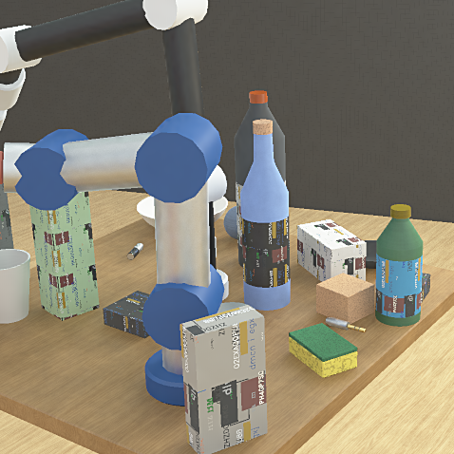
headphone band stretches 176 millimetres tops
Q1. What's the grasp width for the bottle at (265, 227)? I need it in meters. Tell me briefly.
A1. roughly 0.07m

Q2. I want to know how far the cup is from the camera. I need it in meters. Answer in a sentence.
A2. I'd estimate 1.39m.

